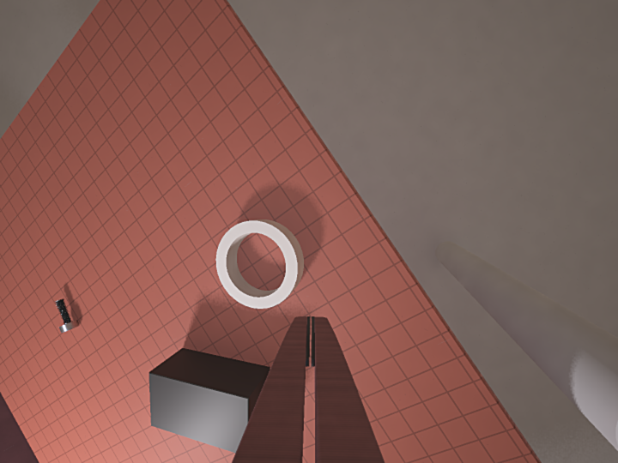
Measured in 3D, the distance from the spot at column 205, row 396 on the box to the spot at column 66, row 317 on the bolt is 293 mm.
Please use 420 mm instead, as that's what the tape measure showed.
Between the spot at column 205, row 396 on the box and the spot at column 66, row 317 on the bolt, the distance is 420 mm.
